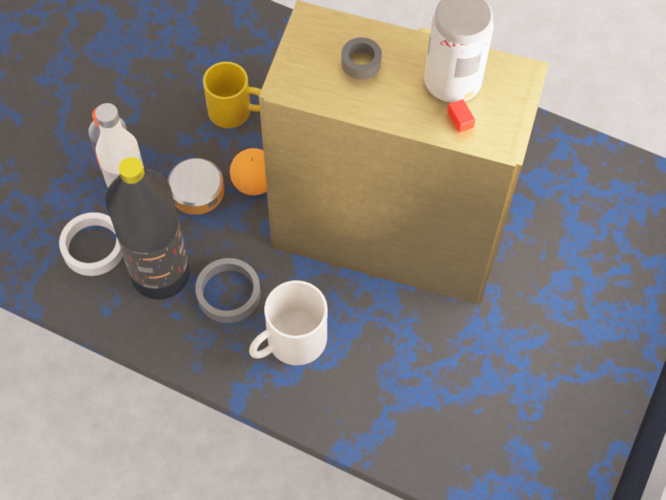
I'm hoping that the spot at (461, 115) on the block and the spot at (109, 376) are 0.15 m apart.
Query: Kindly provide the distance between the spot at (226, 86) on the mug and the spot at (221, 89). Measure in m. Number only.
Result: 0.01
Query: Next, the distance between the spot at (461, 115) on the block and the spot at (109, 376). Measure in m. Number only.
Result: 1.37
